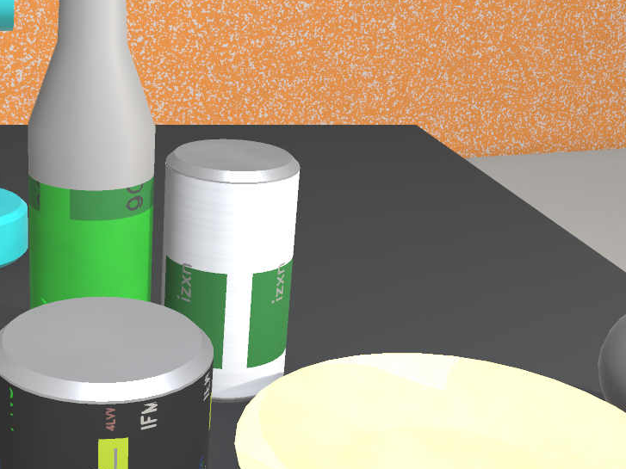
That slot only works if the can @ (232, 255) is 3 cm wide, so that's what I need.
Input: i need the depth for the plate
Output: About 48.9 cm
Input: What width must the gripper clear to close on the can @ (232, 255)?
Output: About 6.4 cm
